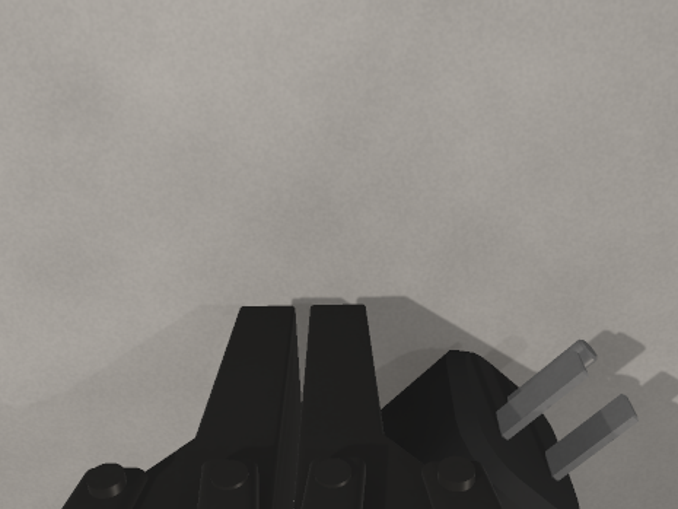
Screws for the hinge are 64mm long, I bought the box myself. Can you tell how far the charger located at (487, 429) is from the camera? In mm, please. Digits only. 127
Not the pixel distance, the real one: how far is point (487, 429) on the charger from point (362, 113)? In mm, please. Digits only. 57
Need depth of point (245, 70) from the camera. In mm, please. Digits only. 132
